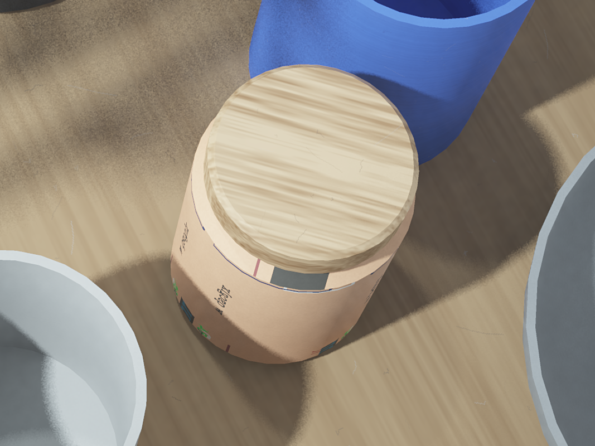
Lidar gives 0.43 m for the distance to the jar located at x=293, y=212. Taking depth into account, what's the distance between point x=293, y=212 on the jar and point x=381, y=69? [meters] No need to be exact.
around 0.05 m
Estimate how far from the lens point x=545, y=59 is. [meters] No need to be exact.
around 0.55 m
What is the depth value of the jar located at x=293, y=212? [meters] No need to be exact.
0.43 m
